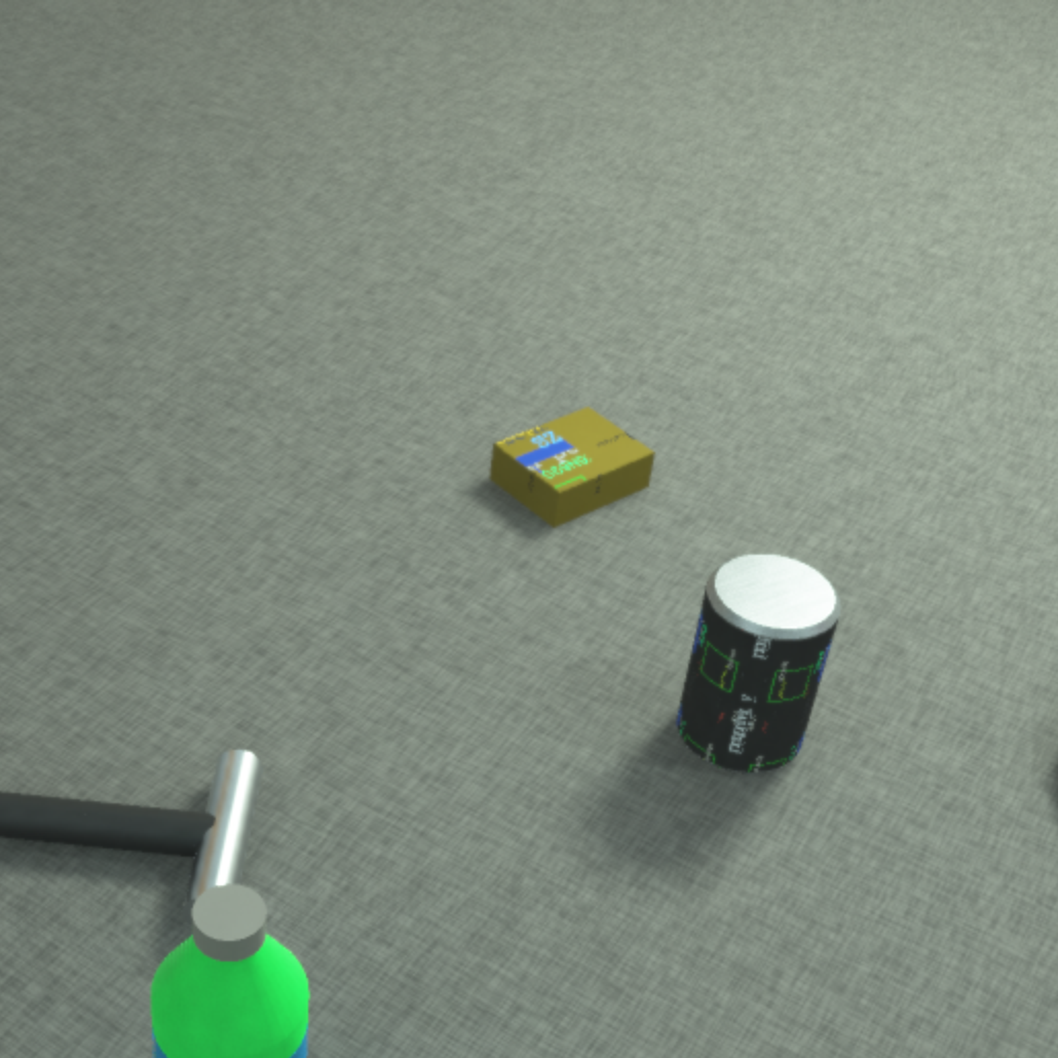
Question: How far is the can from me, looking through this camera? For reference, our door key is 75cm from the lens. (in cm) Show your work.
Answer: True size ≈ 12.5 cm
Opposite edges: (730, 768), (783, 557)
Size in pixels = √((783 − 730)² + (768 − 557)²) = 218 px
Focal length ≈ 1740 px
Distance from the camera = focal length × true size ÷ size in pixels = 1740 × 12.5 ÷ 218 = 99.8 cm
